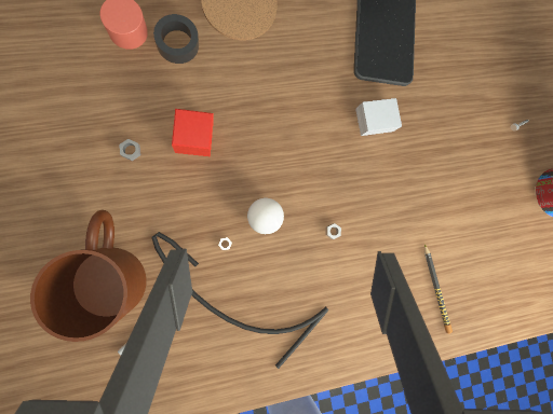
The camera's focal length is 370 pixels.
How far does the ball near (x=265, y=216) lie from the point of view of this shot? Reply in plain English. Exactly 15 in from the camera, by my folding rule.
It's 15 in, as stated.
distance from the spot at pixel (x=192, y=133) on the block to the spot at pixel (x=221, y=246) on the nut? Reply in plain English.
Straight line: 4.9 in.
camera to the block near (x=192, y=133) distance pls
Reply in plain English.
That's 14.8 in.
